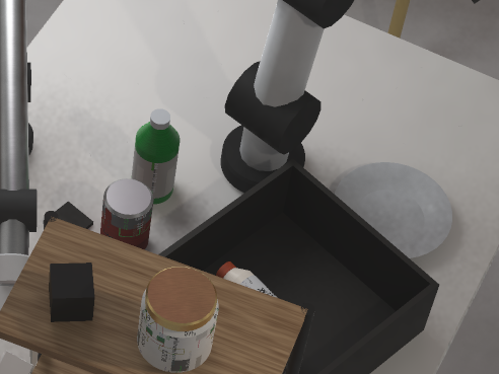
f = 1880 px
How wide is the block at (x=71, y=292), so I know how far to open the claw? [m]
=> 0.05 meters
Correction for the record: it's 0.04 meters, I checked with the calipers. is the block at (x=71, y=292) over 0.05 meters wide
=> no
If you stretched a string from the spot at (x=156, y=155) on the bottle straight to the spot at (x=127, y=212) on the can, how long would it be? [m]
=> 0.09 meters
